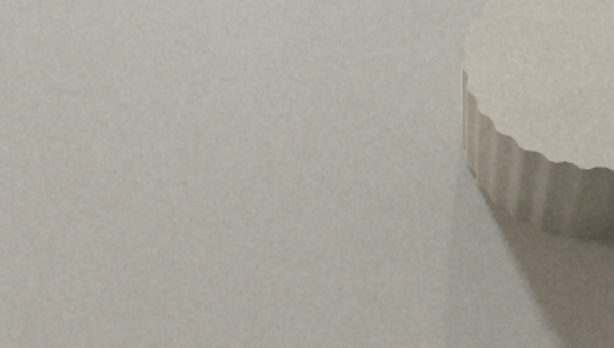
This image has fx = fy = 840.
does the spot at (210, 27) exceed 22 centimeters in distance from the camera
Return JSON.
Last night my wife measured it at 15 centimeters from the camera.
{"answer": false}
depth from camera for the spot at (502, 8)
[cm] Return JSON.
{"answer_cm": 12}
